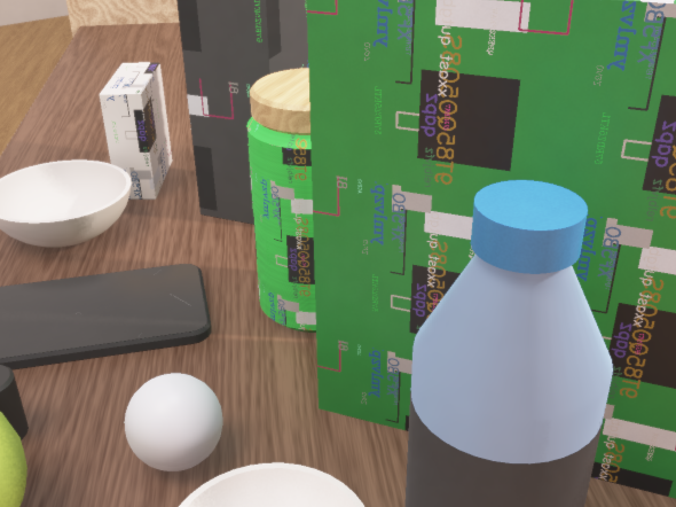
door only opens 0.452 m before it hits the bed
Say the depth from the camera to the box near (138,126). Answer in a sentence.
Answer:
Relative to the camera, the box near (138,126) sits at a depth of 0.571 m.
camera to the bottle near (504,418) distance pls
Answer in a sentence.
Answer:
Seen from the camera, the bottle near (504,418) lies at a depth of 0.221 m.
